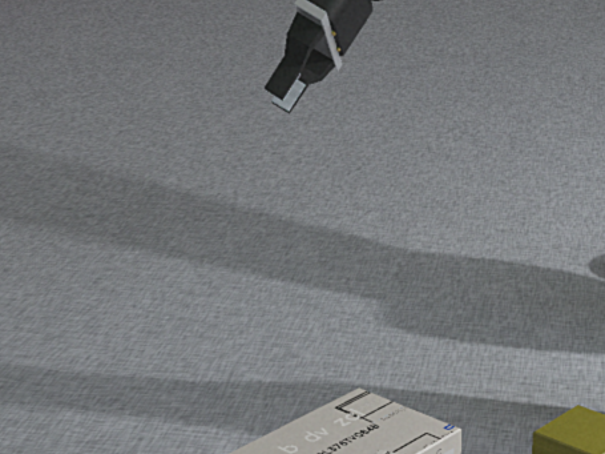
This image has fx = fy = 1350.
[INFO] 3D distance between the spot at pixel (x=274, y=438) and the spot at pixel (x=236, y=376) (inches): 9
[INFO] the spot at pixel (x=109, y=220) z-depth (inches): 46
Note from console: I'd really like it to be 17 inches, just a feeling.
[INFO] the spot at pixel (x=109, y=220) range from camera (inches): 46
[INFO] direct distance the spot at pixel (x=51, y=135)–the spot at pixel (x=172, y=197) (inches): 10
